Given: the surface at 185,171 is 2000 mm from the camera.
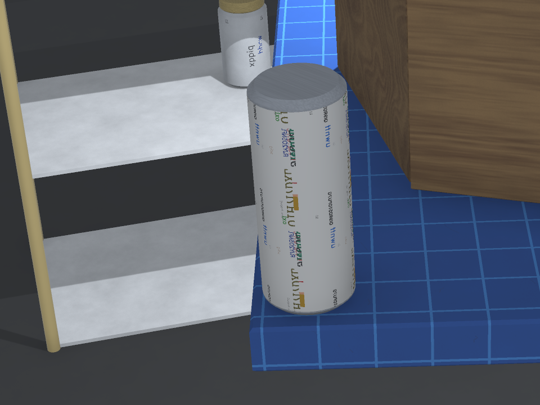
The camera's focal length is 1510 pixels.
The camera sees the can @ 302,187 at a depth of 639 mm.
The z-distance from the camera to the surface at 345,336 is 669 mm.
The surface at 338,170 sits 643 mm from the camera.
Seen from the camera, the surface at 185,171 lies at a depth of 2000 mm.
